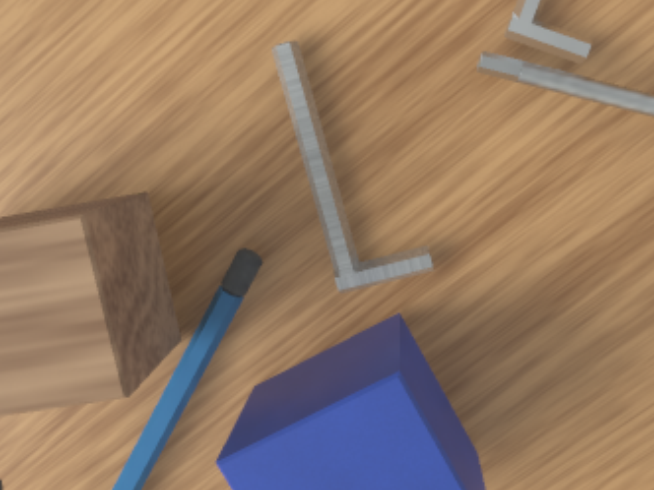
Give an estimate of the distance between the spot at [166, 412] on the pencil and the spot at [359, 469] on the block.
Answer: 6.7cm
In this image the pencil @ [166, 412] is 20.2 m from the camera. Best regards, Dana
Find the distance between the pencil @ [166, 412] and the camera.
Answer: About 20.2cm, going by the photo. Is 20.2 m a typo?
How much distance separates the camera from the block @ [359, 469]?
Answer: 15.8cm
